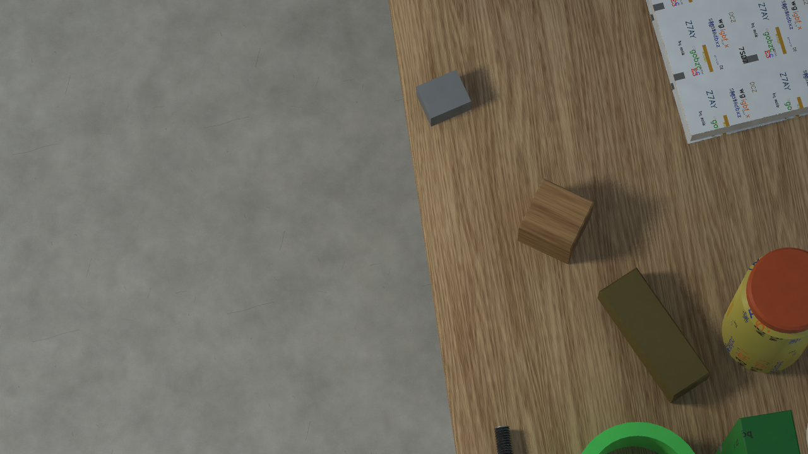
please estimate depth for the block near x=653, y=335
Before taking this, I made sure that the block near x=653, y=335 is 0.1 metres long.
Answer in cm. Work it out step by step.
Real span = 10.0 cm (your figure)
Edge pixels: (615, 280), (691, 389)
Span in pixels = √((691 - 615)² + (389 - 280)²) = 133 px
Focal length ≈ 2390 px
Depth = focal length · real span / span in pixels = 2390 · 10.0 / 133 = 179.7 cm
